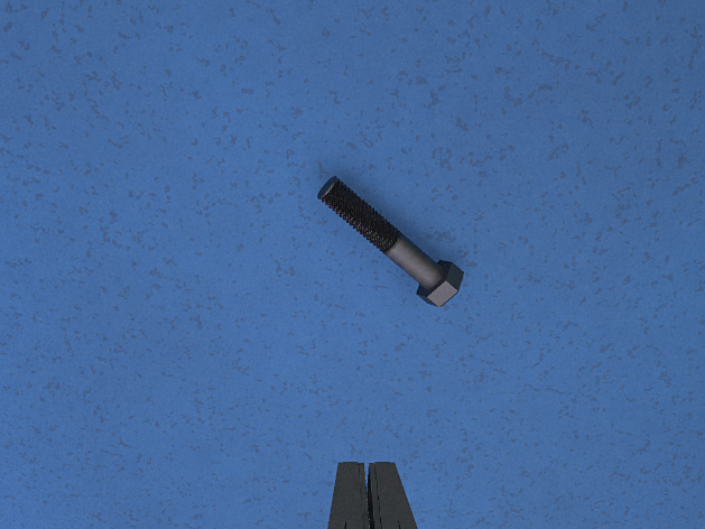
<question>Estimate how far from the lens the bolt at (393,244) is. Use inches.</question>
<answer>approx. 8.8 inches</answer>
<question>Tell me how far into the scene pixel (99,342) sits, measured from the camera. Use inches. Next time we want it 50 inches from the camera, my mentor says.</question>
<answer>approx. 10.1 inches</answer>
